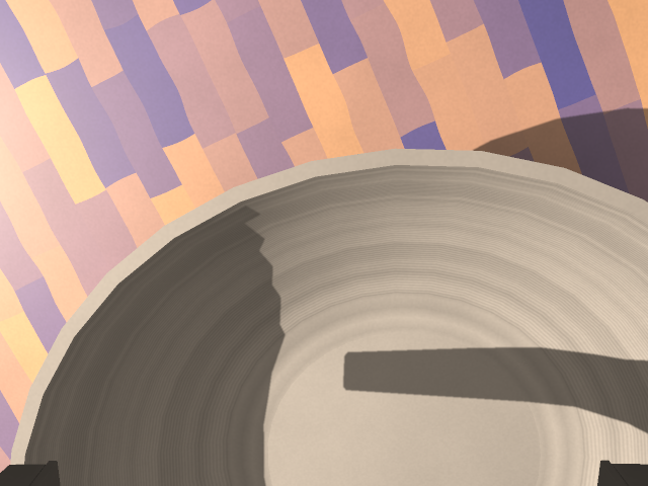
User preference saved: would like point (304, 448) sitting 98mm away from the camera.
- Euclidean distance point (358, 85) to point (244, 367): 79mm
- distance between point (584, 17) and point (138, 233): 124mm
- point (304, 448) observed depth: 176mm
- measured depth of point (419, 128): 158mm
